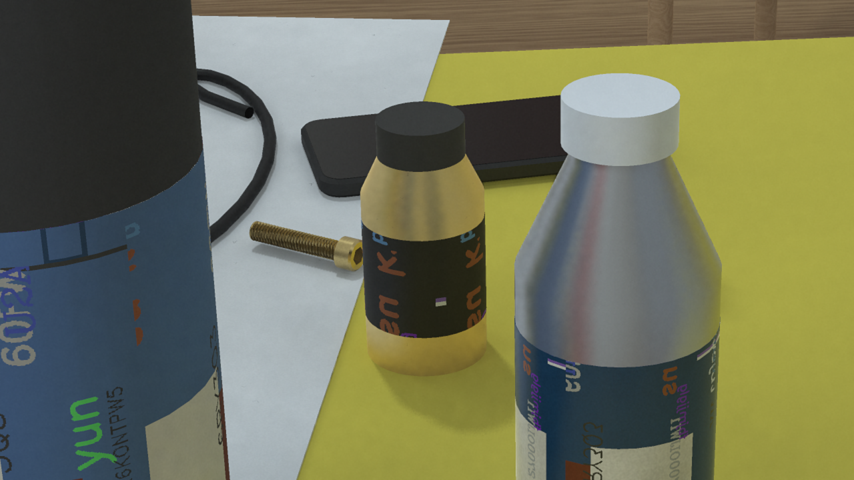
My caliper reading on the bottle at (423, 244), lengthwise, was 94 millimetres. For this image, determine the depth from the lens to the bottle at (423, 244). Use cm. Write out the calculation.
Real size ≈ 9.4 cm (as stated)
Opposite edges: (419, 101), (427, 375)
Size in pixels = √((427 − 419)² + (375 − 101)²) = 274 px
Focal length ≈ 2080 px
Depth = focal length × real size / size in pixels = 2080 × 9.4 / 274 = 71.4 cm
